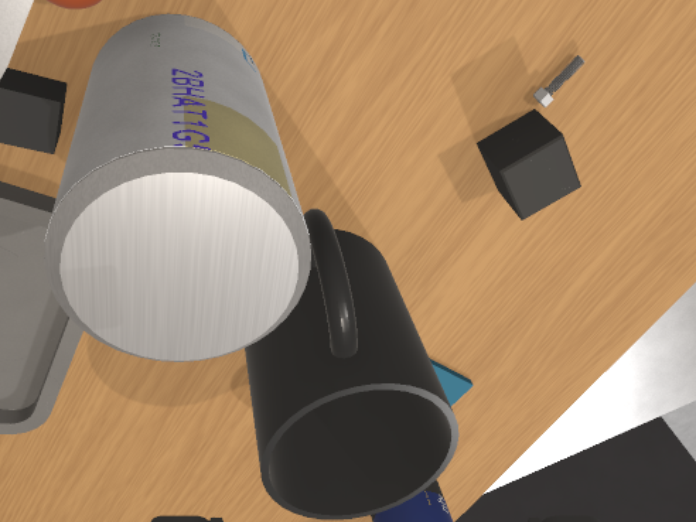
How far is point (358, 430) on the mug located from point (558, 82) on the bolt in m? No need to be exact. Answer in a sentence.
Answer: My estimate is 0.18 m.
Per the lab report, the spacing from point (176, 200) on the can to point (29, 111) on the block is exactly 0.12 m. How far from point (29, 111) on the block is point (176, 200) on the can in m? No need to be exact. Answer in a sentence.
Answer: It comes to 0.12 m.
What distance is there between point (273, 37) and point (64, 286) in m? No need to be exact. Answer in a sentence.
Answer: It comes to 0.15 m.
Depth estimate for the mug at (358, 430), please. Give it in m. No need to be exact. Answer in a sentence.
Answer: It's 0.32 m away.
